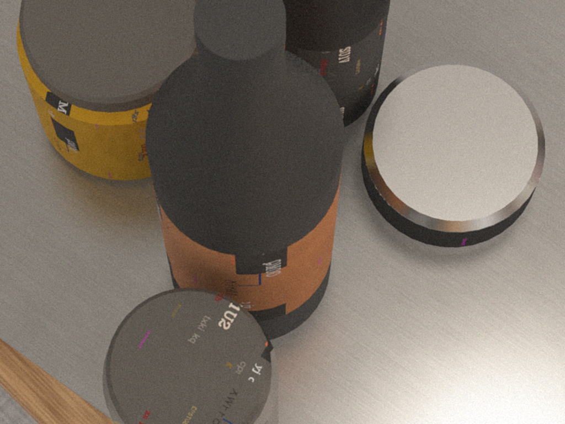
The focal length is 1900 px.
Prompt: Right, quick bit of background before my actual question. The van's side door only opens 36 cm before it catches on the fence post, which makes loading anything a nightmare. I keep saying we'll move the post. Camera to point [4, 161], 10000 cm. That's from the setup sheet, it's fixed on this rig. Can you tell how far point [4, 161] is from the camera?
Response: Roughly 92 cm. The 10000 cm figure must have the wrong number or unit.

